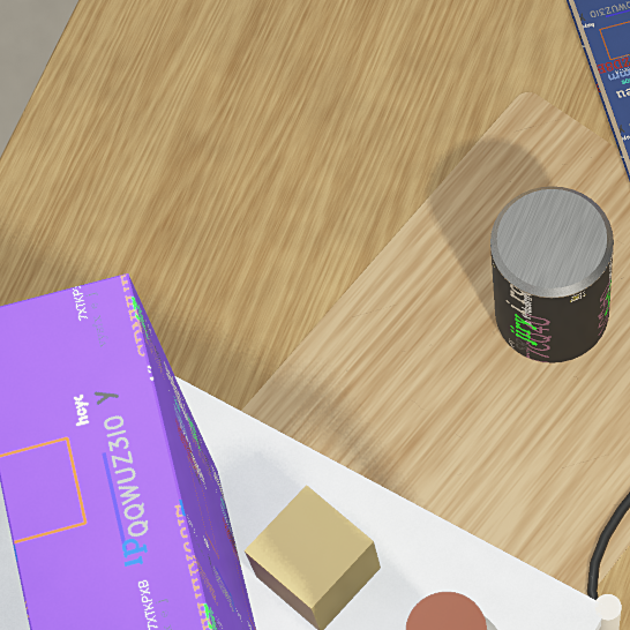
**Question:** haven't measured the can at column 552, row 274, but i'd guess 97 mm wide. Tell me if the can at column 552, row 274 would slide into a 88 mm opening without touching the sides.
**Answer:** Yes.

